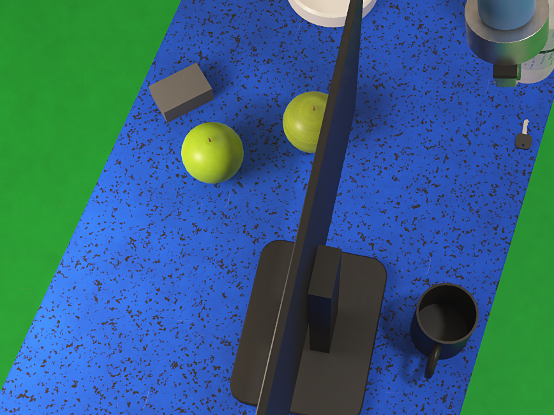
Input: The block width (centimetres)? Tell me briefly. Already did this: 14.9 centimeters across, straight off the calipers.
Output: The physical width of the block comes out to 14.9 centimeters.
